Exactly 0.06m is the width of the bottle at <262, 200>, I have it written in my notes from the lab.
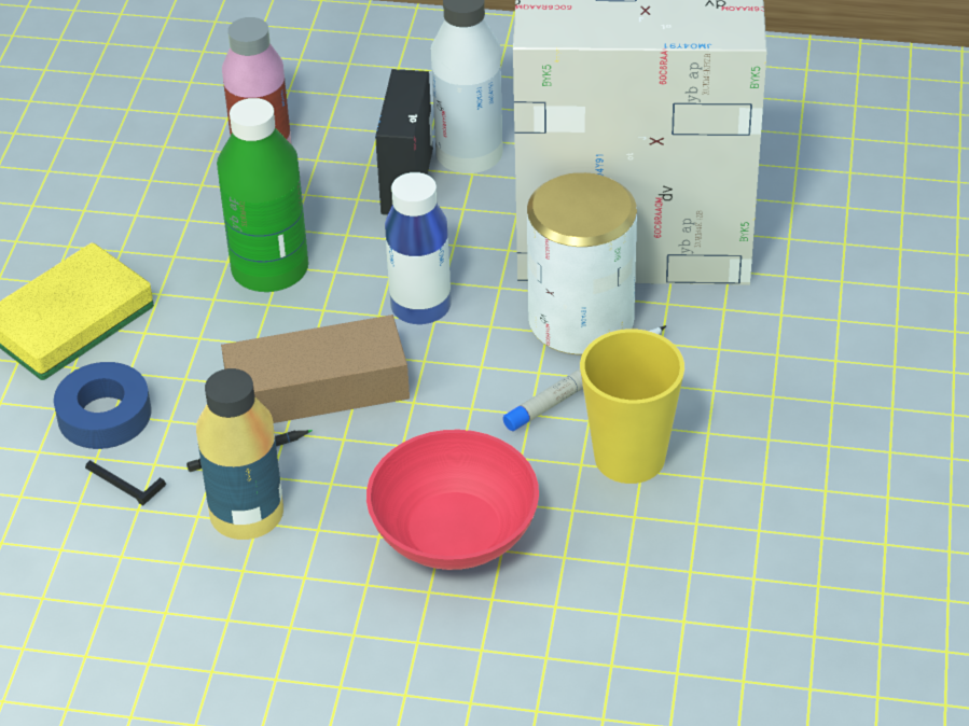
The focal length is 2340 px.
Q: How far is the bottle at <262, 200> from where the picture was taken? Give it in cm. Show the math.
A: Real span = 6.0 cm (given)
Edge pixels: (221, 200), (301, 190)
Span in the image = sqrt((301 - 221)**2 + (200 - 190)**2) = 81 px
Distance = focal length * real span / span in the image = 2340 * 6.0 / 81 = 173.3 cm
